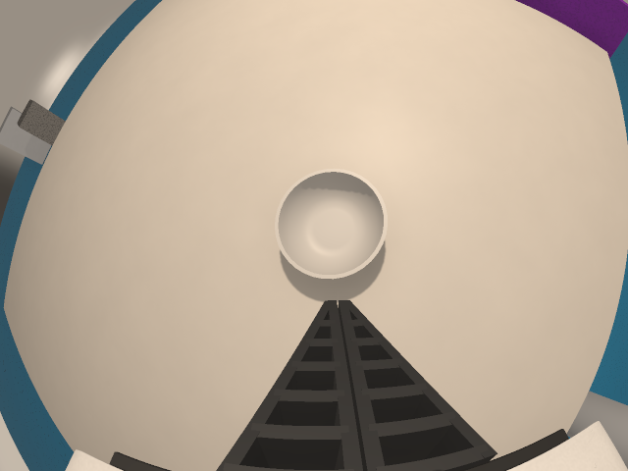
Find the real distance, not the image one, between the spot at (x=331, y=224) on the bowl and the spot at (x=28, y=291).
about 0.649 m
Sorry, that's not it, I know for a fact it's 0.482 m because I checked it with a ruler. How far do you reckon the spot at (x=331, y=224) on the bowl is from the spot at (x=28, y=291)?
0.482 m
